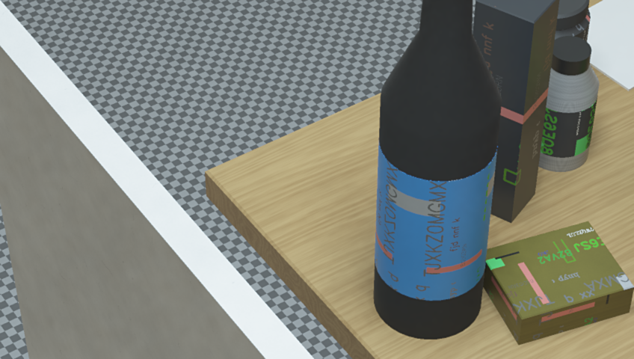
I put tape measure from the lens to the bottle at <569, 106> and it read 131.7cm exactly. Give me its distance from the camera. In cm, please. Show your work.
Depth = 131.7 cm (given)
So the depth is 131.7 cm.
